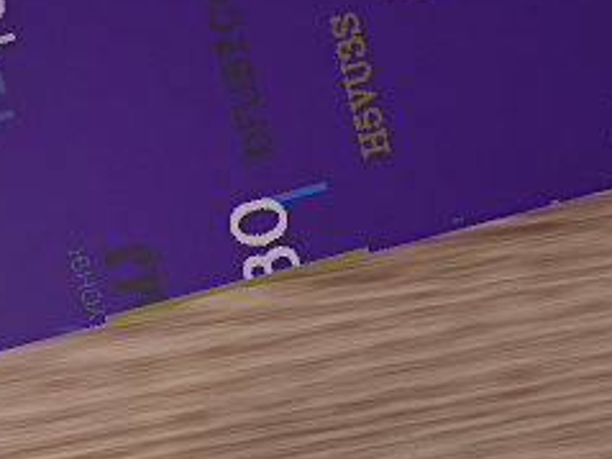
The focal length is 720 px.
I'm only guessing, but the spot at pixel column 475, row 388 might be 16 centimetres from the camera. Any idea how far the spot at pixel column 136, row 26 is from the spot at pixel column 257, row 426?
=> 7.3 centimetres
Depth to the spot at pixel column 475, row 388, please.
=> 13 centimetres
